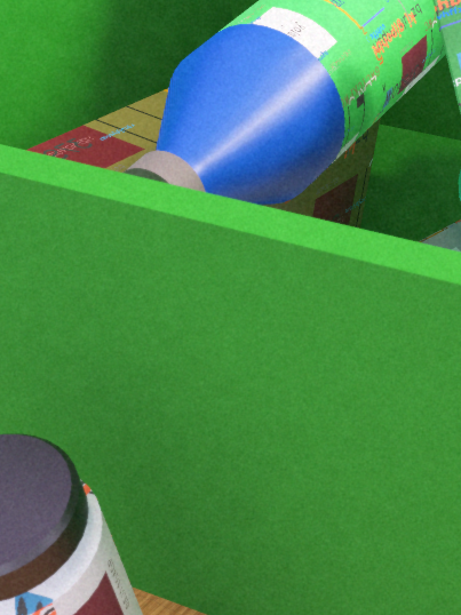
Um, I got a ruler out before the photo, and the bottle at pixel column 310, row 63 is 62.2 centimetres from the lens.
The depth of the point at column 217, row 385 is 55.1 centimetres.
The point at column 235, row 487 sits 59.1 centimetres from the camera.
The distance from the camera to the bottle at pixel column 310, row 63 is 62.2 centimetres.
